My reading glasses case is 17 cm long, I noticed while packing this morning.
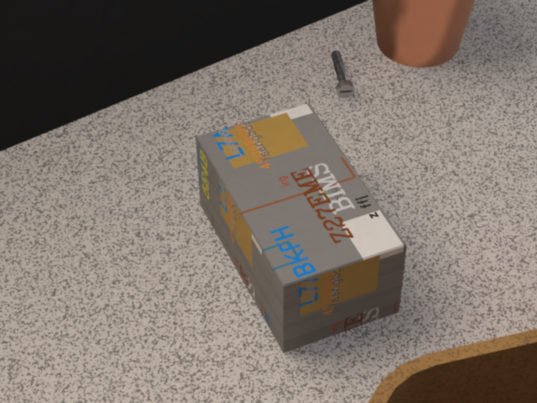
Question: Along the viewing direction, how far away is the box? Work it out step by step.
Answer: Actual size ≈ 12.8 cm
Endpoints: (245, 122), (359, 325)
Size in pixels = √((359 − 245)² + (325 − 122)²) = 233 px
Focal length ≈ 1240 px
Depth = focal length × actual size / size in pixels = 1240 × 12.8 / 233 = 68.1 cm
